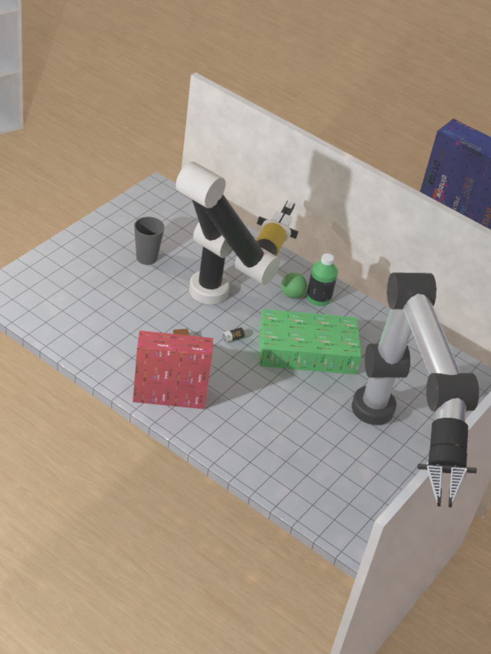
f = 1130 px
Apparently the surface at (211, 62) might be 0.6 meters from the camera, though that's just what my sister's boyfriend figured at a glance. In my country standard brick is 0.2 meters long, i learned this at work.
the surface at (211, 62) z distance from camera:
4.9 meters.
